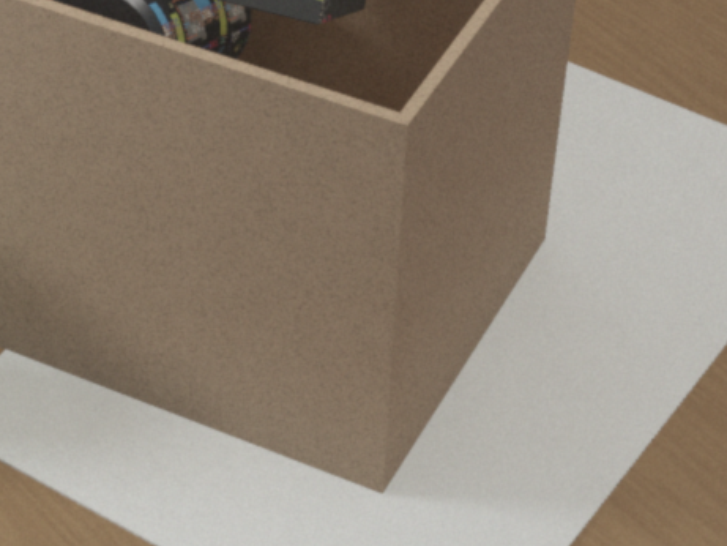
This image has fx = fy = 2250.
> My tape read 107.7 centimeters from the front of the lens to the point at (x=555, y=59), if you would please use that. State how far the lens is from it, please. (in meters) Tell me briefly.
The camera is 1.077m from the point at (x=555, y=59).
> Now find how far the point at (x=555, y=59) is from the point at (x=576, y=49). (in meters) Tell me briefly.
It comes to 0.228m.
